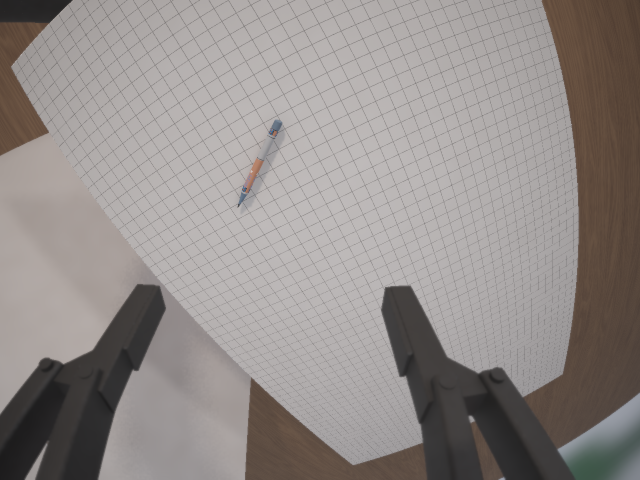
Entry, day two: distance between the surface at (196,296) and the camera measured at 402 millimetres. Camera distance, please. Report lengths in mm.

402

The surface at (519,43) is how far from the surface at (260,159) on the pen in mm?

309

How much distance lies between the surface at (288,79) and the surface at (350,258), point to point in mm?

209

